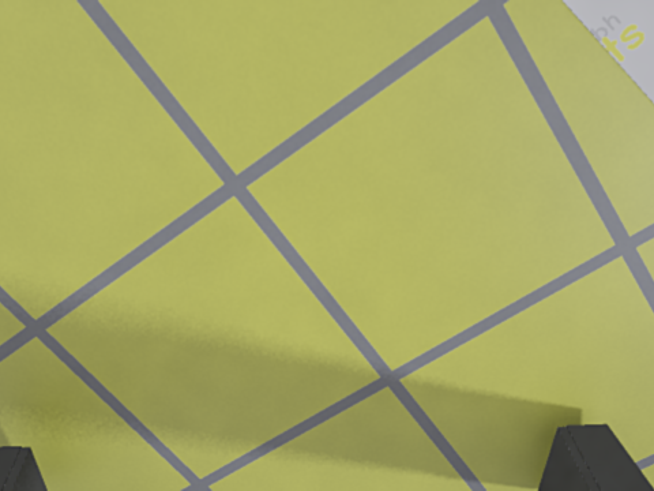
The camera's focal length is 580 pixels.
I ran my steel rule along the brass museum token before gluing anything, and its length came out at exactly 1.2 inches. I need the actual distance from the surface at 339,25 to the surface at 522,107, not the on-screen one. 1.4 inches
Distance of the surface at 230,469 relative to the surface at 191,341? 1.4 inches
